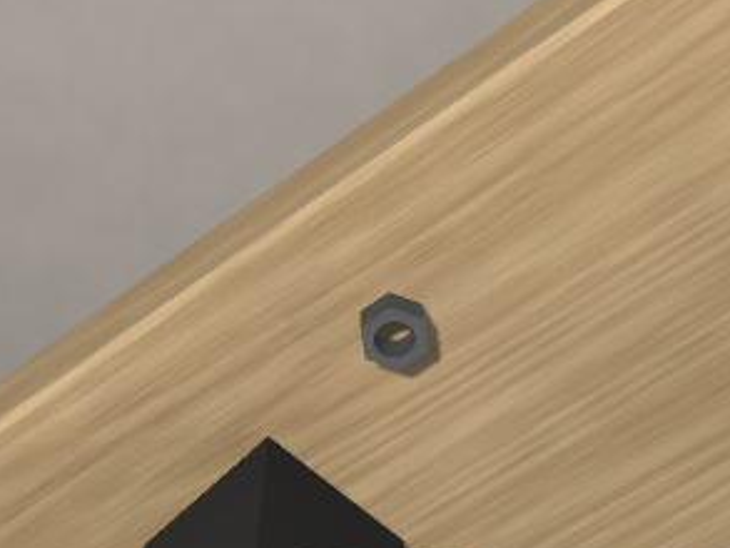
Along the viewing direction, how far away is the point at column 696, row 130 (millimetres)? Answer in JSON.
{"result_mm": 218}
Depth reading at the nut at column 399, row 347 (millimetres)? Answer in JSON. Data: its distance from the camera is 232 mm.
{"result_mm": 232}
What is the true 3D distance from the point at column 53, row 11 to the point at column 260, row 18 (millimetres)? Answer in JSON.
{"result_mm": 146}
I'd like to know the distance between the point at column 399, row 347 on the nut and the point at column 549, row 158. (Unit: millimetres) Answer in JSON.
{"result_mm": 48}
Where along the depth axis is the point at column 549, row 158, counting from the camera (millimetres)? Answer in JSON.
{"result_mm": 217}
